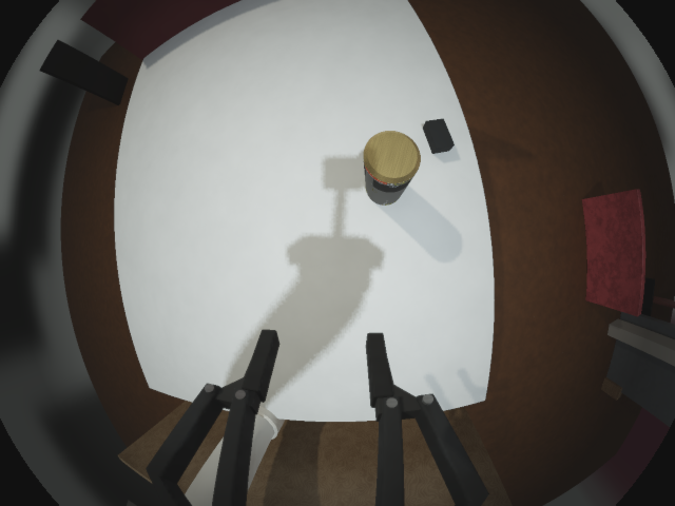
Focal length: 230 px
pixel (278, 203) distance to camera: 346 mm
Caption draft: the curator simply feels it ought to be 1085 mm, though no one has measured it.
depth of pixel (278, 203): 346 mm
